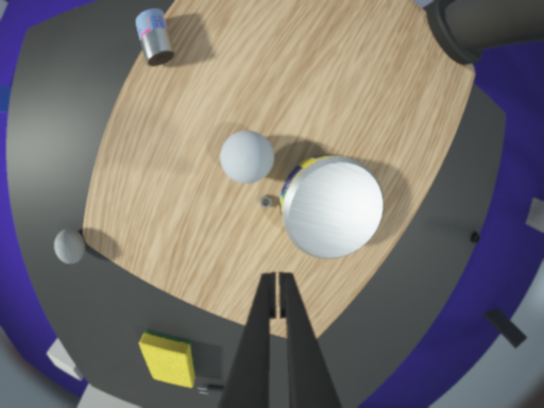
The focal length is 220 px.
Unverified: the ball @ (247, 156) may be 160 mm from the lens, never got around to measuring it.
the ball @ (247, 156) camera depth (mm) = 141
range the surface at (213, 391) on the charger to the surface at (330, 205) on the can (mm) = 362
